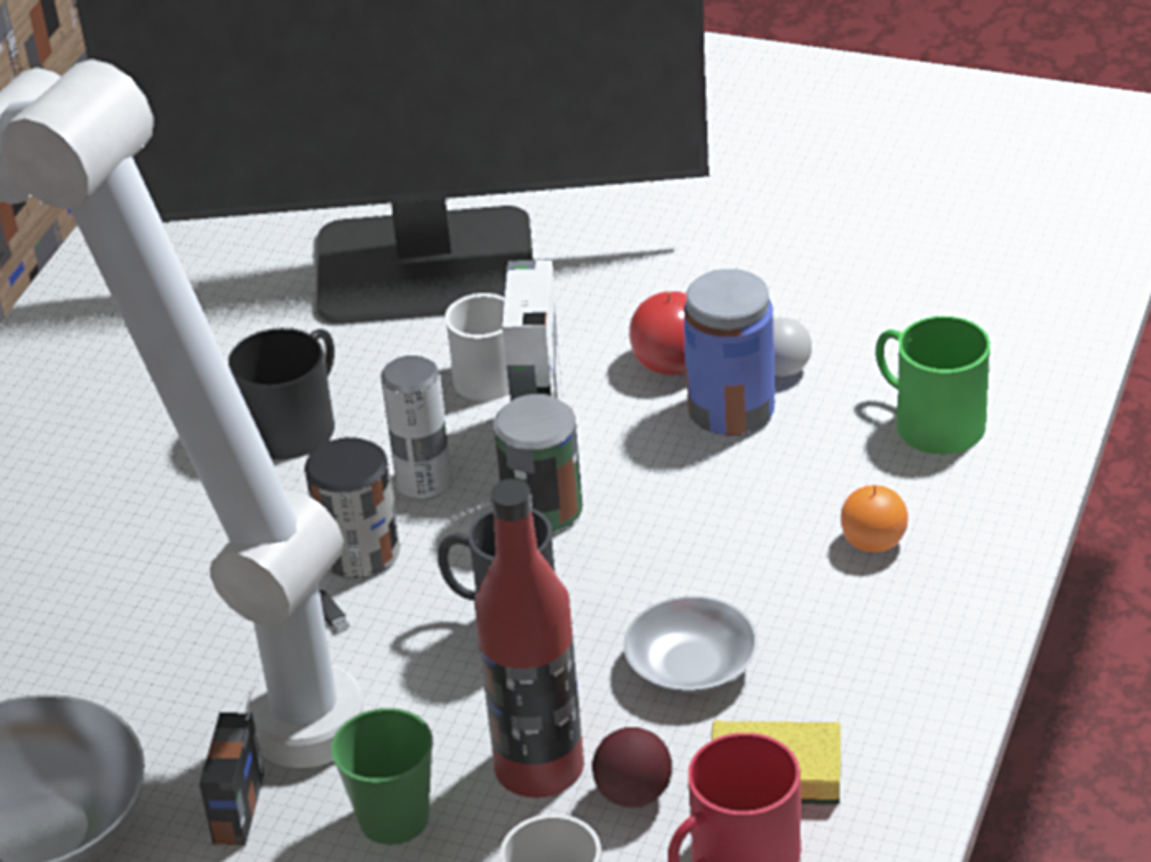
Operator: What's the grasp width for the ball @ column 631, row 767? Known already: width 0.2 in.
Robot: That 0.2 in doesn't fit this picture. I'd estimate 0.2 ft.
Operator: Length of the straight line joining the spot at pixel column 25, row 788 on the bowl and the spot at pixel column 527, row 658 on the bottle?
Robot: 1.5 ft
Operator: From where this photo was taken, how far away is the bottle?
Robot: 7.2 ft
